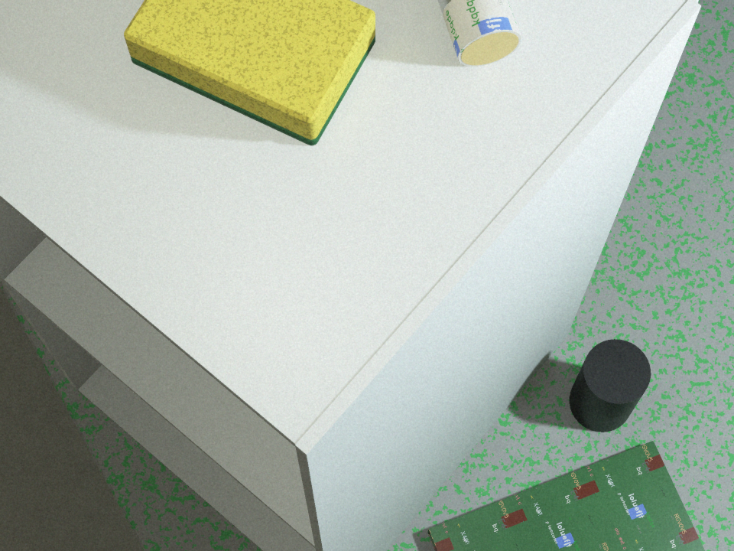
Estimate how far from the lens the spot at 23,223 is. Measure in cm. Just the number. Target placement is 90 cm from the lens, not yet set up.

96.3

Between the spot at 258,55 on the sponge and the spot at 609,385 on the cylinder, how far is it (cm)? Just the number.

54.1

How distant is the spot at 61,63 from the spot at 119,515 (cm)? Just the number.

134.6

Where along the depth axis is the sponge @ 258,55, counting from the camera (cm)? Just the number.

71.6

